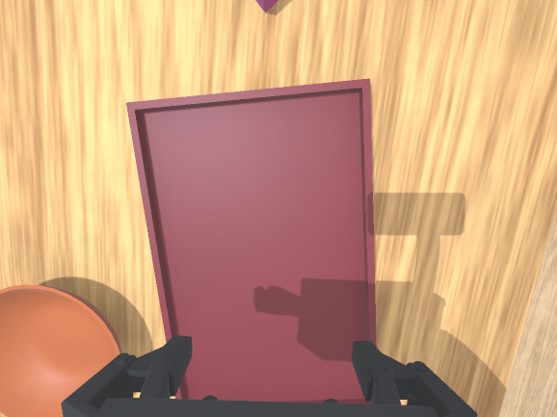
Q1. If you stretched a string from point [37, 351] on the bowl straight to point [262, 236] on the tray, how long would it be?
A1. Approximately 23.7 centimetres.

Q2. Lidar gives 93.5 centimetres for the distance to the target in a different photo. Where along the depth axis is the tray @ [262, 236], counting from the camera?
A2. Approximately 22.9 centimetres.

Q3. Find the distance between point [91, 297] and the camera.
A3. Approximately 24.8 centimetres.

